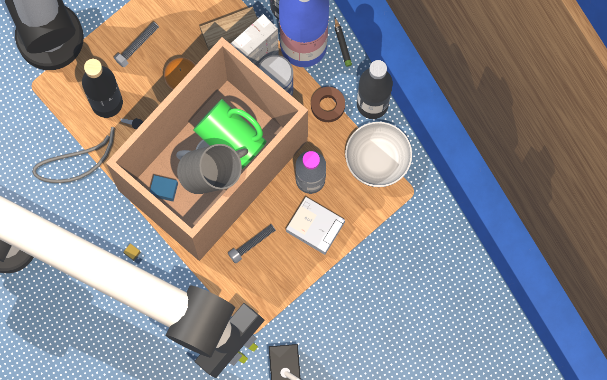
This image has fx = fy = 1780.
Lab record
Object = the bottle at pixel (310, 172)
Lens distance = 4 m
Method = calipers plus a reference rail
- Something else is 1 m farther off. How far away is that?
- 5 m
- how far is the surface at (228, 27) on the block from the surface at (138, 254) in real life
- roughly 0.58 m
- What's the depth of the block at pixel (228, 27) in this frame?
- roughly 4.21 m
